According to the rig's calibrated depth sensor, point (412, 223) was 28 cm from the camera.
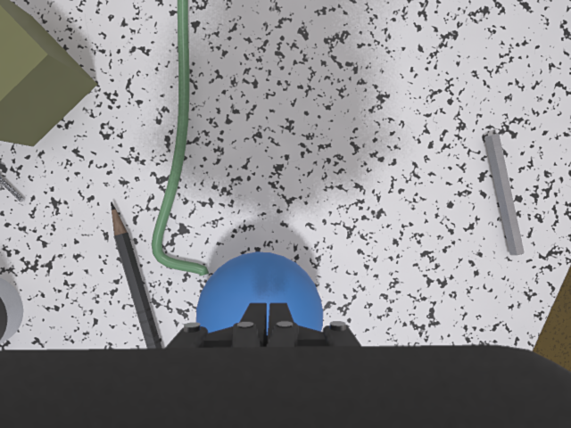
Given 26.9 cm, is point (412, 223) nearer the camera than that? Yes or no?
No.
